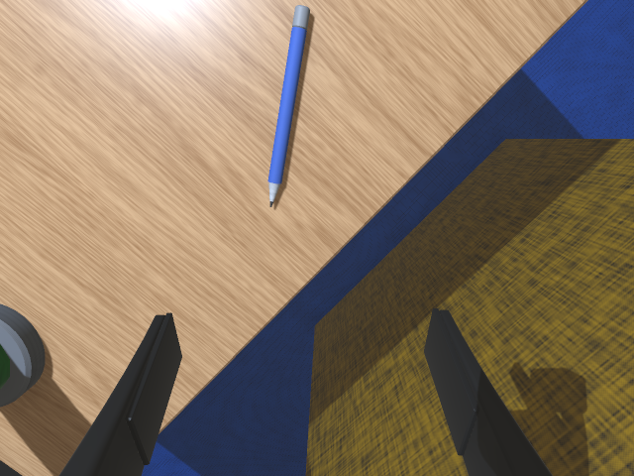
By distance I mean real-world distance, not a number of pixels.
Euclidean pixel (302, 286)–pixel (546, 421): 12.1 in.
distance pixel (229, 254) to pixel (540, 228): 22.6 in.
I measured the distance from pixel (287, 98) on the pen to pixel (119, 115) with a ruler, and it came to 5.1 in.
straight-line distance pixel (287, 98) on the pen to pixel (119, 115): 5.1 in.
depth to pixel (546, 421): 17.1 in.
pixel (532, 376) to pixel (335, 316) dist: 29.5 in.
